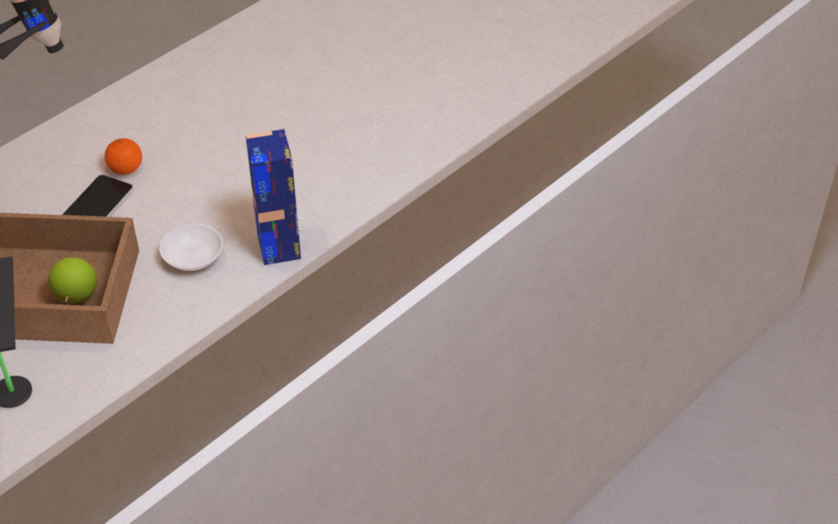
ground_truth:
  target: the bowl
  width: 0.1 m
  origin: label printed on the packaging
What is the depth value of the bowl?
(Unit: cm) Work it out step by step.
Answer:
Actual size = 10.0 cm (as stated)
Edges: (160, 246), (222, 246)
Size in the image = 222 − 160 = 62 px
Focal length ≈ 1380 px
Depth = focal length × actual size / size in the image = 1380 × 10.0 / 62 = 222.6 cm
